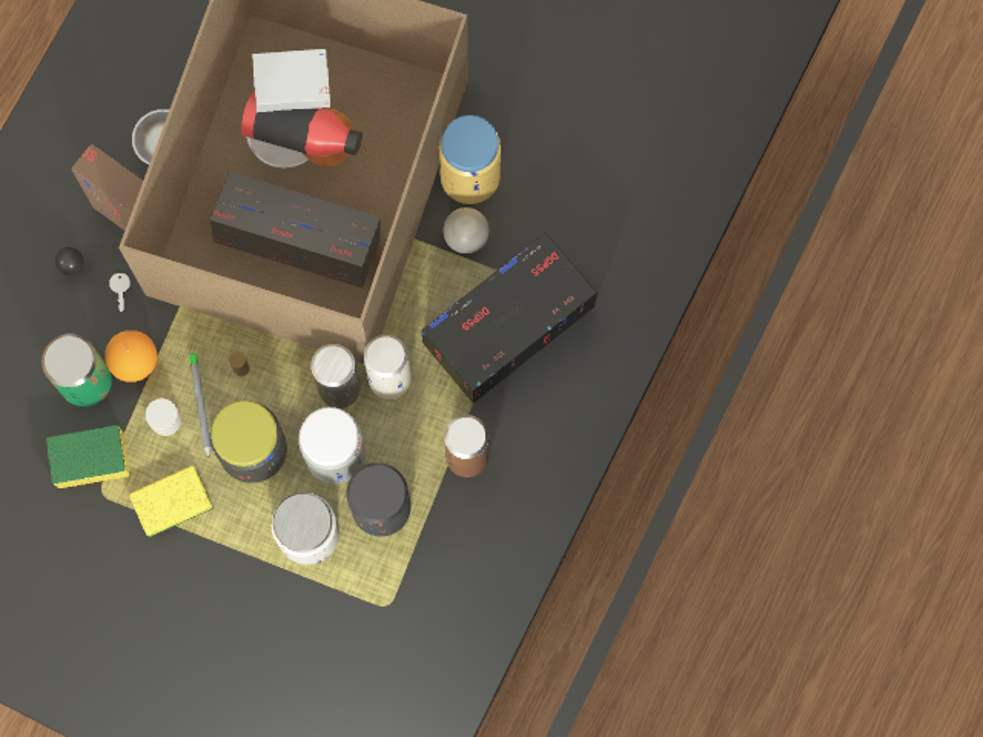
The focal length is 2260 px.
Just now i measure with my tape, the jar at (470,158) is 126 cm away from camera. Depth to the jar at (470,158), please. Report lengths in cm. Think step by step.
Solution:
Depth ≈ 126.0 cm (as stated)
There's nothing to calculate: the depth is 126.0 cm.
